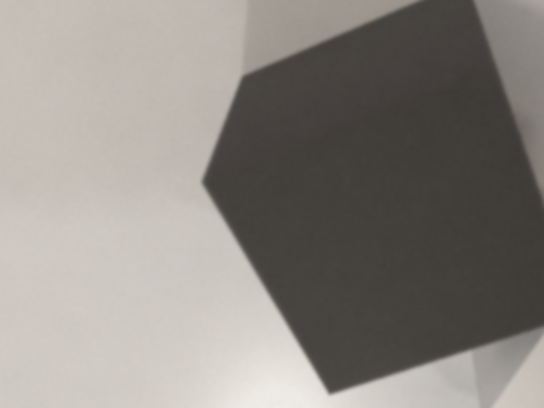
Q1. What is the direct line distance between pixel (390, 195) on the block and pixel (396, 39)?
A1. That's roughly 23 millimetres.

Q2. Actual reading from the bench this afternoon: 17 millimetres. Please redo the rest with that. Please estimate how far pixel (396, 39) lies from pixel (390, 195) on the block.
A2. According to the information above, 17 millimetres.

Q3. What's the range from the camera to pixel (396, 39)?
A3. The camera is 77 millimetres from pixel (396, 39).

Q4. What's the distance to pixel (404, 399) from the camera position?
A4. It's 109 millimetres away.

